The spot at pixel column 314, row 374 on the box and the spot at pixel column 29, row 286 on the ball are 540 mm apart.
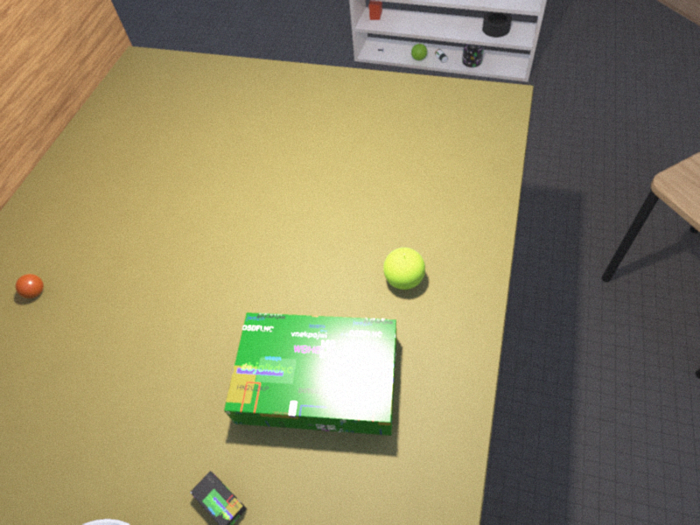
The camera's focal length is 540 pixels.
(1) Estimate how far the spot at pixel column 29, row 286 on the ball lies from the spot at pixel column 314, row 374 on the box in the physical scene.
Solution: 540 mm.
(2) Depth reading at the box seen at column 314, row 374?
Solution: ~775 mm.
